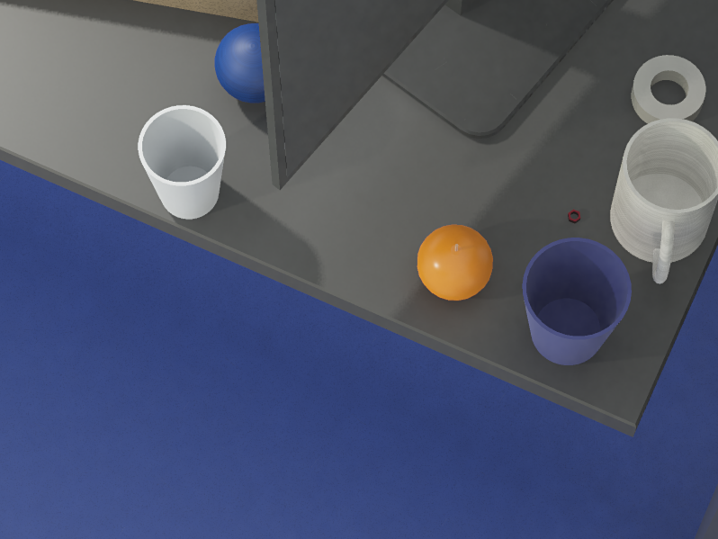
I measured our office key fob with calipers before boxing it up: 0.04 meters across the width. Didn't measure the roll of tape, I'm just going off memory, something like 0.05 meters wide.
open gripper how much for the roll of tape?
The width of the roll of tape is 0.06 meters.
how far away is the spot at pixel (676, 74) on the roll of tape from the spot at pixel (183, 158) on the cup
Measured point to point, the spot at pixel (183, 158) on the cup and the spot at pixel (676, 74) on the roll of tape are 0.42 meters apart.
